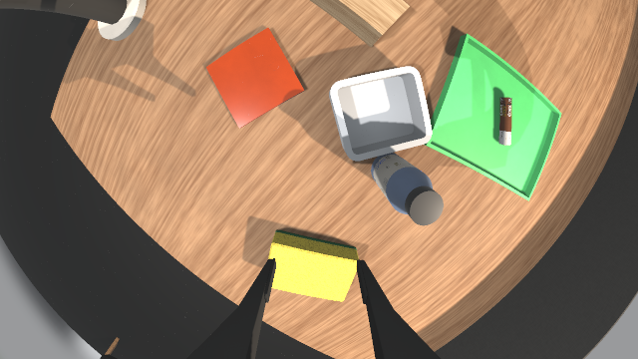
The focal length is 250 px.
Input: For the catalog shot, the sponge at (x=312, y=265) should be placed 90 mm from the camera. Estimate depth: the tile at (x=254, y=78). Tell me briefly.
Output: Depth: 266 mm.
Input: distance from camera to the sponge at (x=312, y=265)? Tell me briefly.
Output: Its depth is about 303 mm.
